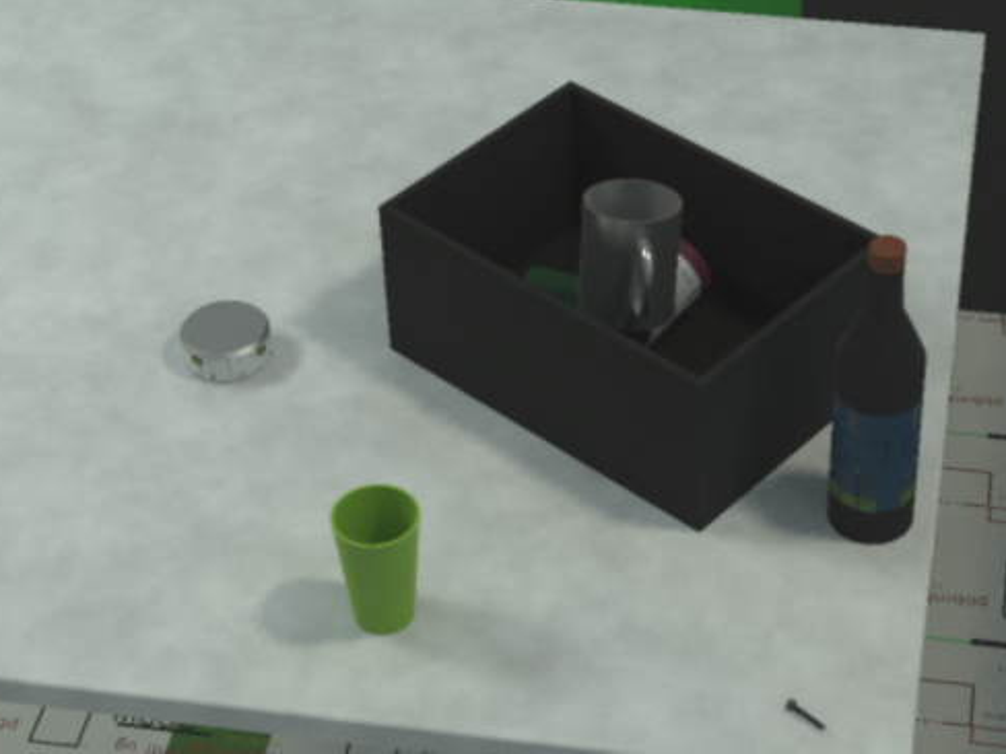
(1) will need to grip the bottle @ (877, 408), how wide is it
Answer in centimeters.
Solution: about 7 centimeters
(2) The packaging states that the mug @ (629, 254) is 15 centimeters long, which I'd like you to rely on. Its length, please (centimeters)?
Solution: 15 centimeters
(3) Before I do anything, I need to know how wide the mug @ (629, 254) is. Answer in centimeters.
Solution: about 9 centimeters
